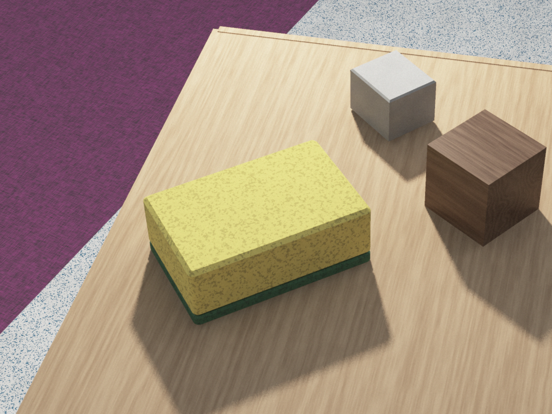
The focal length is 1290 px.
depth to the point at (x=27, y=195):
100 inches
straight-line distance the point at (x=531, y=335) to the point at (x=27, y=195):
80 inches
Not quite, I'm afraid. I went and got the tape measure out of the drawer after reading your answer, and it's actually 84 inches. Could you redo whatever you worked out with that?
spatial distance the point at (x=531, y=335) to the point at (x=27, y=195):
84 inches
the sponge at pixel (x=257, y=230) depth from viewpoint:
25 inches
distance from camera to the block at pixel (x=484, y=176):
26 inches
